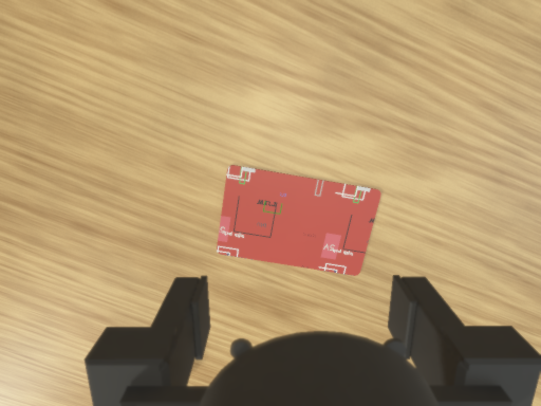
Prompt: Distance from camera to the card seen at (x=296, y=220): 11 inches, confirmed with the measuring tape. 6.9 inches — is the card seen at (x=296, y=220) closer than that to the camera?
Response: No.

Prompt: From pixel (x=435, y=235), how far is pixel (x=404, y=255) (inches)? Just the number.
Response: 1.1

